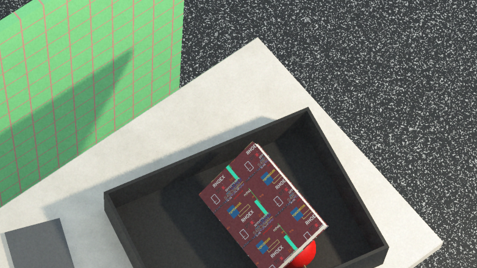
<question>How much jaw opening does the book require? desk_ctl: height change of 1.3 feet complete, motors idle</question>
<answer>approximately 0.5 feet</answer>
